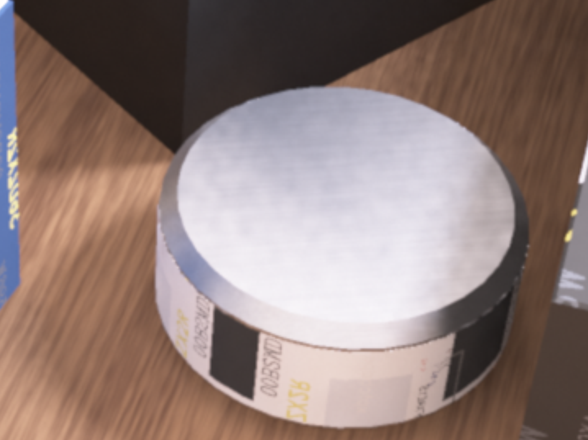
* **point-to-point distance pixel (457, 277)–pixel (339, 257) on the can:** 0.03 meters
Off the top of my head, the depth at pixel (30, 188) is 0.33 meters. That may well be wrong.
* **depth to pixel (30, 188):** 0.51 meters
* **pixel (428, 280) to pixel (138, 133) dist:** 0.11 meters
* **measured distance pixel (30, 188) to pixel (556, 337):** 0.16 meters
